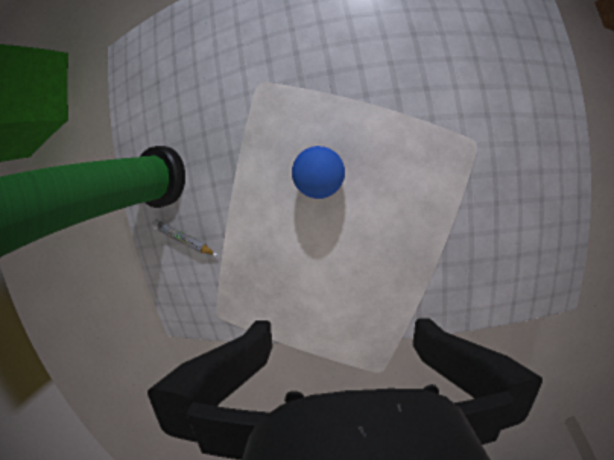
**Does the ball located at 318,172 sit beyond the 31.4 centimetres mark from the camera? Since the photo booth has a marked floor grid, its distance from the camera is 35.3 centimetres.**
Yes

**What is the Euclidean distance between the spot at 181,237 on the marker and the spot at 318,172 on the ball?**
It comes to 30.7 centimetres.

